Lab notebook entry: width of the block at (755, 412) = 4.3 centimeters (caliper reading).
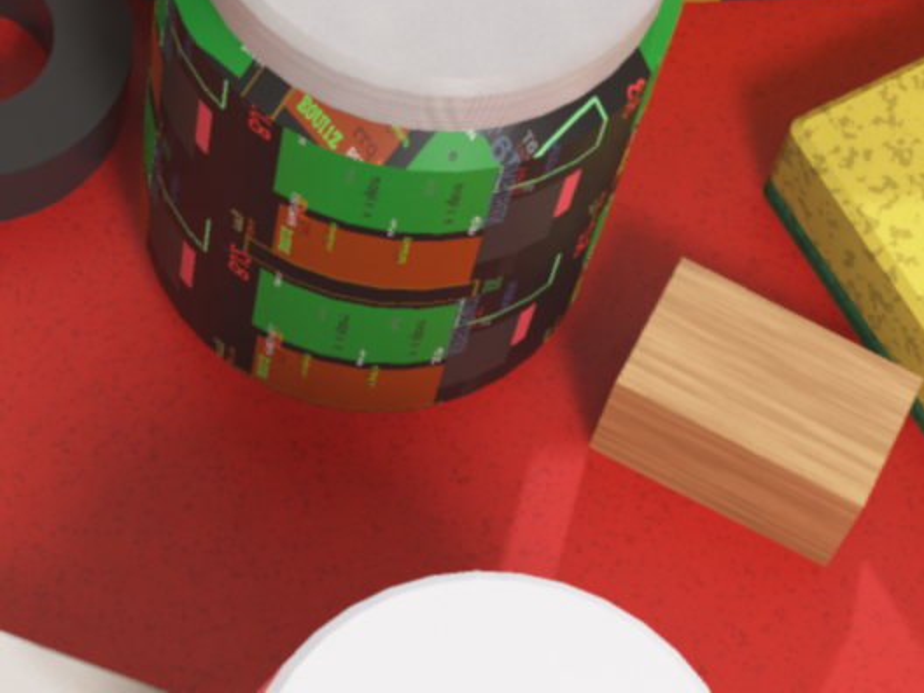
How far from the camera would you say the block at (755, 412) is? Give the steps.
True size ≈ 4.3 cm (given)
Edges: (631, 350), (877, 473)
Apparent size = √((877 − 631)² + (473 − 350)²) = 275 px
Focal length ≈ 3200 px
Distance = focal length × true size ÷ apparent size = 3200 × 4.3 ÷ 275 = 50.0 cm
